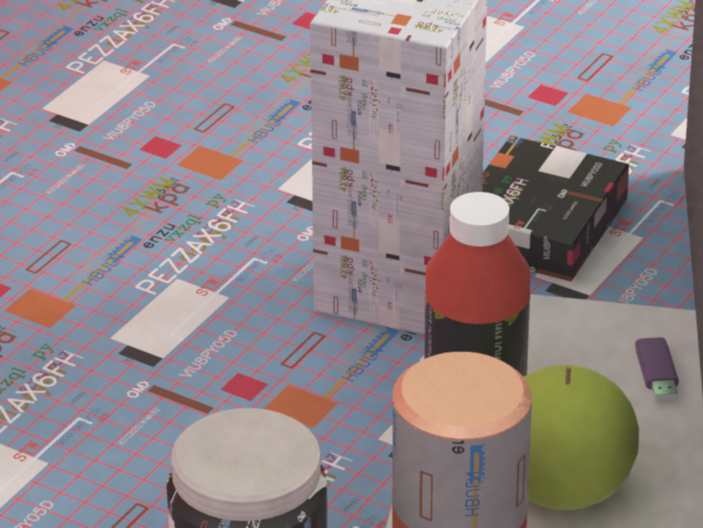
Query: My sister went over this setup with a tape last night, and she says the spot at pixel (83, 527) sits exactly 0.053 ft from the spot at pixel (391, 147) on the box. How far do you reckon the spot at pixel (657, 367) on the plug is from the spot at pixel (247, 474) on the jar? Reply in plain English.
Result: About 1 ft, straight-line.
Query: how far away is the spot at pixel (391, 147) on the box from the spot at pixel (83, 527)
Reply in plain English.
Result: I think there's been a mix-up: it looks like 0.9 ft, not 0.053 ft.
